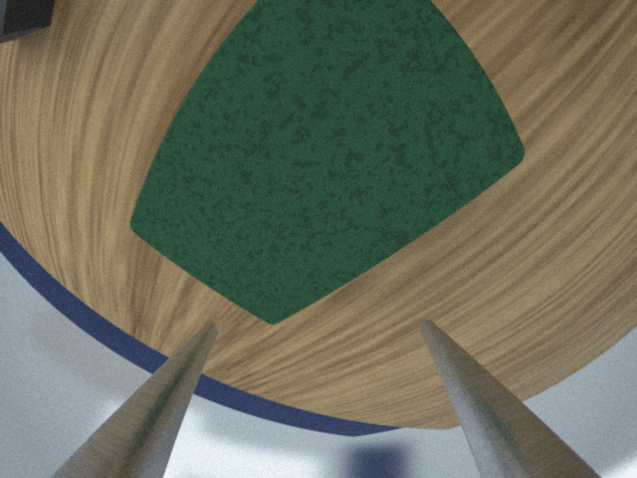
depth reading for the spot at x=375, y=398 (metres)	0.235
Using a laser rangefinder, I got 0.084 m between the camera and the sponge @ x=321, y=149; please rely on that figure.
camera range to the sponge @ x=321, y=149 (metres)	0.084
